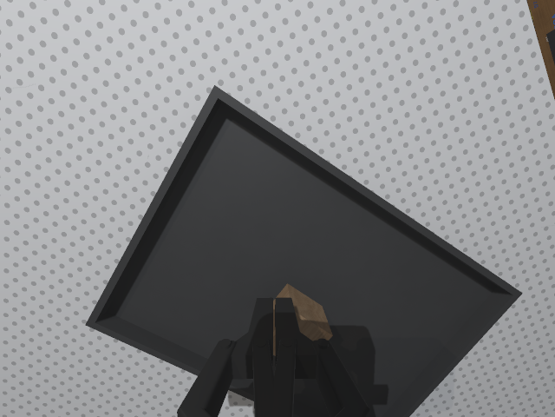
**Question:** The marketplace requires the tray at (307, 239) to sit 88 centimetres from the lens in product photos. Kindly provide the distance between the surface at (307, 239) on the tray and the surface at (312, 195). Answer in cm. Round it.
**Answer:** 4 centimetres

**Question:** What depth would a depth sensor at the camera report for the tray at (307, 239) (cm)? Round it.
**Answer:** 19 centimetres

